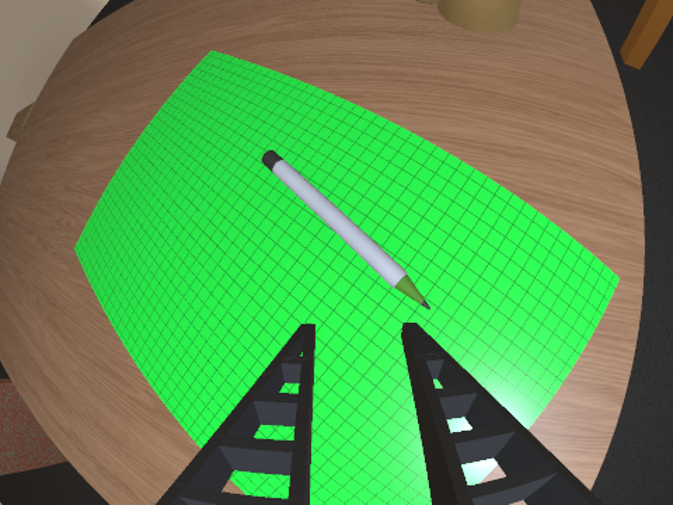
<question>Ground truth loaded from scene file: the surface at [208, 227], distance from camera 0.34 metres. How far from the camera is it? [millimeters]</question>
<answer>340 mm</answer>
